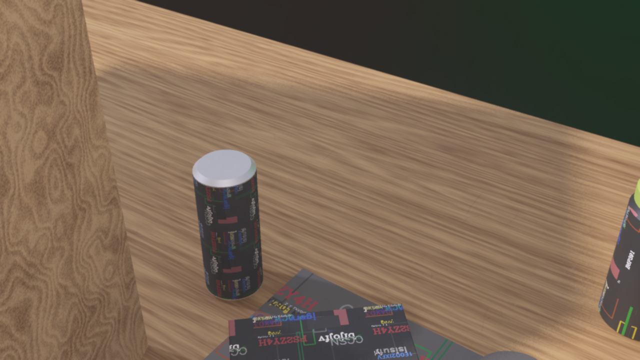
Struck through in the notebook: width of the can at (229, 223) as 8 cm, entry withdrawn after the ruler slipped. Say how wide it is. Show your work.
Depth ≈ 64.7 cm
Opposite edges: (199, 227), (259, 222)
Span in the image = √((259 - 199)² + (227 - 222)²) = 60 px
Focal length ≈ 760 px
True span = depth · span in the image / focal length = 64.7 · 60 / 760 = 5.1 cm
